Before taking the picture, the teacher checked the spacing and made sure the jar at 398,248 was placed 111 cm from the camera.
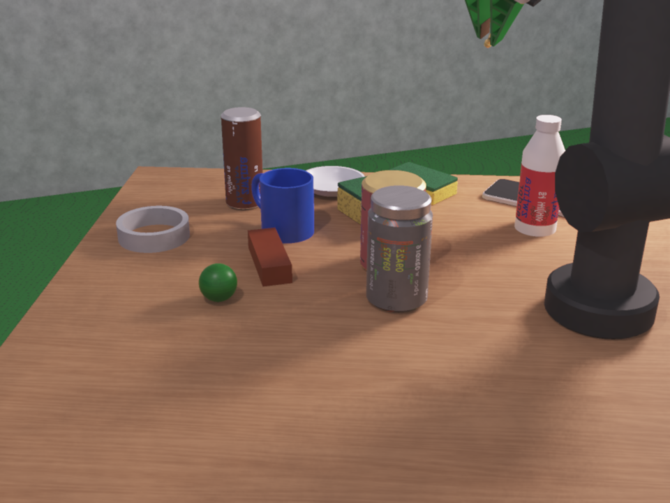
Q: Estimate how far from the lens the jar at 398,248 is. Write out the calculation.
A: Depth = 111.0 cm (from the question)
No estimate is needed, so the answer is 111.0 cm.
